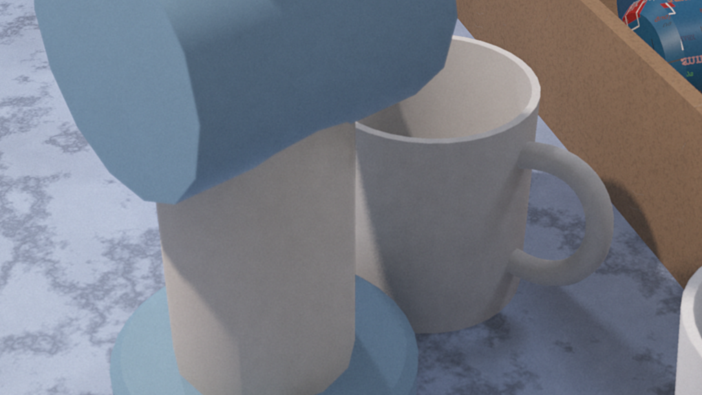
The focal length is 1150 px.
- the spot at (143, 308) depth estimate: 15.7 inches
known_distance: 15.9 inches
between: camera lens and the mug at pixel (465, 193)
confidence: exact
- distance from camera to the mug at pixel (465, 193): 15.9 inches
